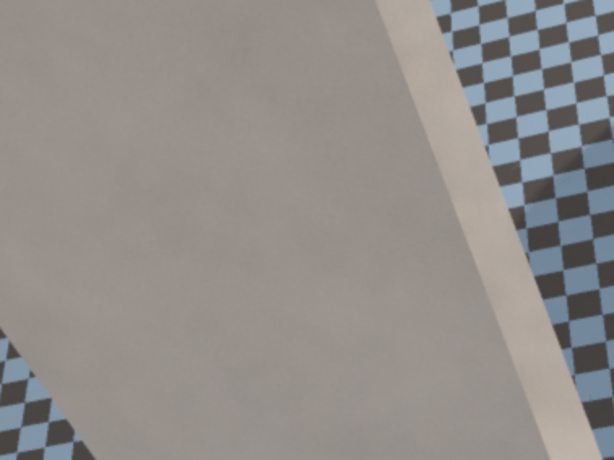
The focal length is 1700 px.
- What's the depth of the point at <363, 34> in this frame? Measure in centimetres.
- Approximately 24.2 cm.
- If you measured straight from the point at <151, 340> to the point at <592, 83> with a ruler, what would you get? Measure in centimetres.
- Approximately 54.4 cm.
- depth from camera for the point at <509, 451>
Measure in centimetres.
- Approximately 31.4 cm.
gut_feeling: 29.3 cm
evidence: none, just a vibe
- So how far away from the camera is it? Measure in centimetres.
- Approximately 31.4 cm.
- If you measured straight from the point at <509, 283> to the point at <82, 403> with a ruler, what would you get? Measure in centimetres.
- Approximately 10.6 cm.
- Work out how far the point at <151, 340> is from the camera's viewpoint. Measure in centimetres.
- Approximately 32.8 cm.
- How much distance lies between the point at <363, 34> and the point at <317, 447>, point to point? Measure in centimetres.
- Approximately 12 cm.
